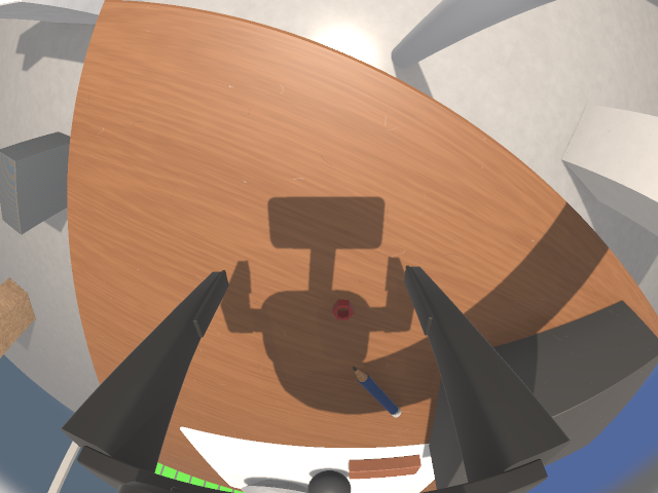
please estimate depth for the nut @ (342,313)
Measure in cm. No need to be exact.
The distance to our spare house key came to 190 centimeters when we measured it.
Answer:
19 centimeters
